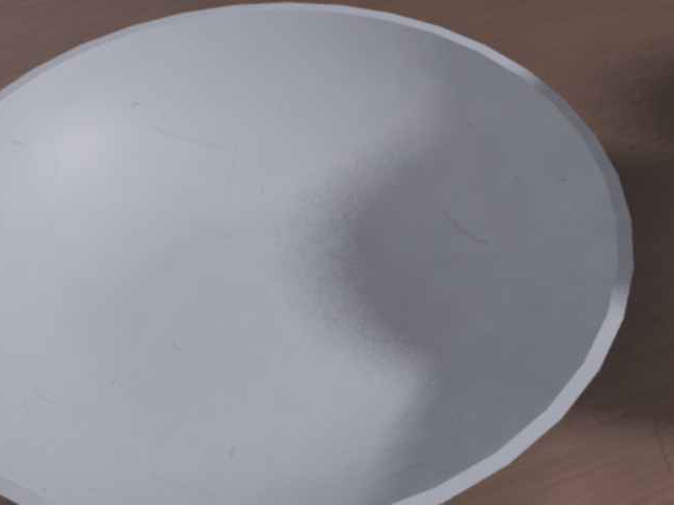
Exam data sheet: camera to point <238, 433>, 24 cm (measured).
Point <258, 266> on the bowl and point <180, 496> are 6.8 cm apart.
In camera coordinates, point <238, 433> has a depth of 24 cm.
